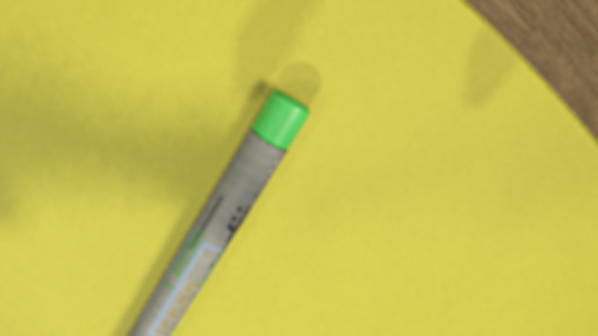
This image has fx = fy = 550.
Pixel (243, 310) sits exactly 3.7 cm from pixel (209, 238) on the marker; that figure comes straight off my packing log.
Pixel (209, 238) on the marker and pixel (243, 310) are 3.7 cm apart.
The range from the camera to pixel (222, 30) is 14.9 cm.
